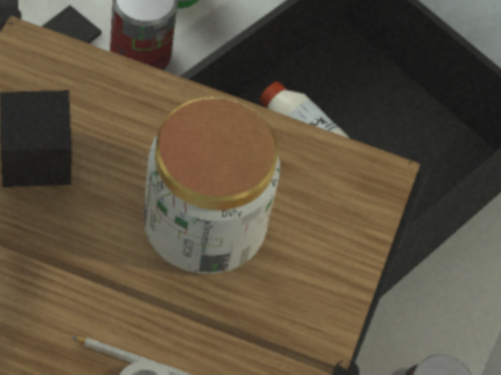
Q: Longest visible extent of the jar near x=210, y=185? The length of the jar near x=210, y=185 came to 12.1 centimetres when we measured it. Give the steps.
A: Real span ≈ 12.1 cm (from the question)
Answer: 12.1 cm
